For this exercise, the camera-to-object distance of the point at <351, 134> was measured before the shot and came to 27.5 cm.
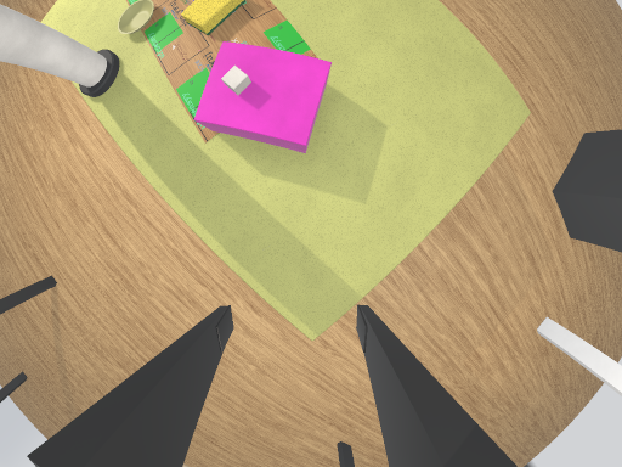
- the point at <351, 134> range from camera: 27.5 cm
